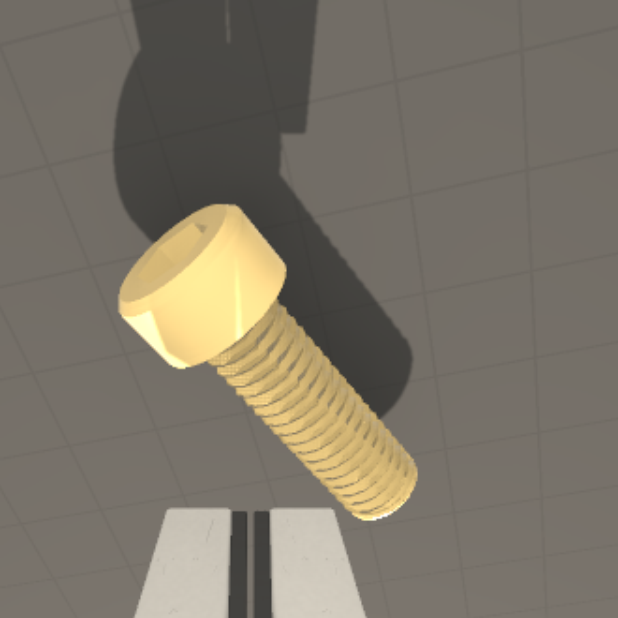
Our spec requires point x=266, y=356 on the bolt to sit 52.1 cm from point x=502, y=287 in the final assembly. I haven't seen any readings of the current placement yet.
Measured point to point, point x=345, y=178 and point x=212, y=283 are 3.2 cm apart.
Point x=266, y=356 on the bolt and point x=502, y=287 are 4.6 cm apart.
